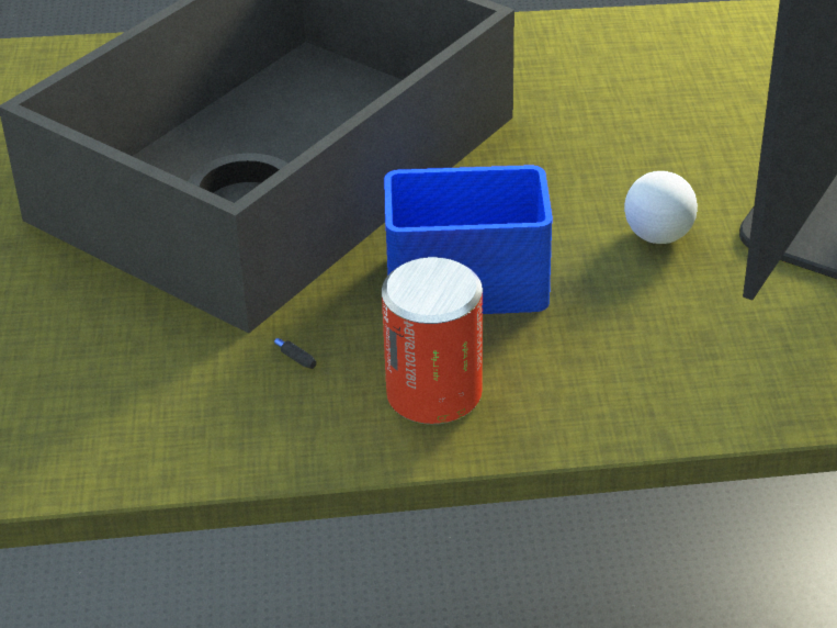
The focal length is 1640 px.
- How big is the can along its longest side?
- 126 millimeters
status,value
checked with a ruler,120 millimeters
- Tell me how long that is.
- 120 millimeters
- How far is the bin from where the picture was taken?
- 1249 millimeters
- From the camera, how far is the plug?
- 1233 millimeters
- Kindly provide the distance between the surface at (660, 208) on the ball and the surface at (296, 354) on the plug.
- 314 millimeters
